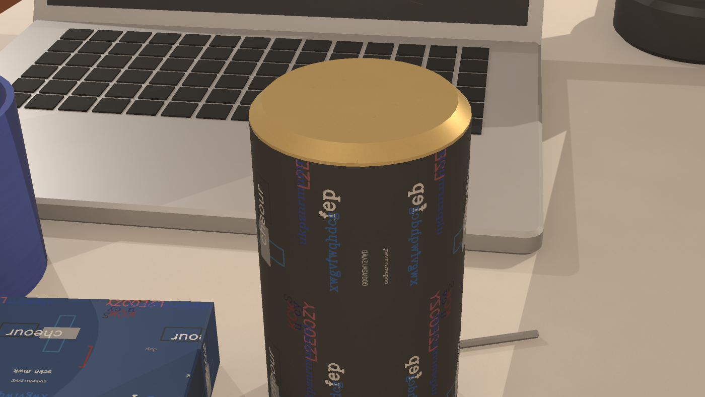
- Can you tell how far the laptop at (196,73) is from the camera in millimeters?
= 585
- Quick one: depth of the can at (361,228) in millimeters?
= 287
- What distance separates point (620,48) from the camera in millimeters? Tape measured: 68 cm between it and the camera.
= 680
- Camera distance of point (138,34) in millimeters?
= 675
